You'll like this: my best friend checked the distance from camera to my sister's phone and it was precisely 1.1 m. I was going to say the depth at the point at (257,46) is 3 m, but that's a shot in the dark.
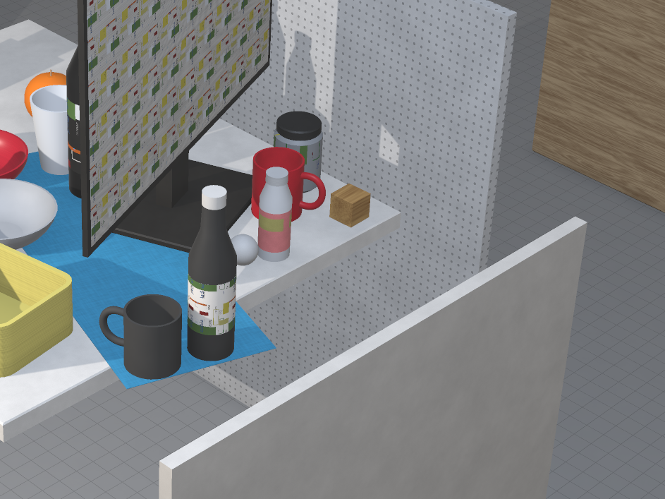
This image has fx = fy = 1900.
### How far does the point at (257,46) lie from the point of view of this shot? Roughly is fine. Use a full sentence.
The z-distance from the camera to the point at (257,46) is 2.8 m.

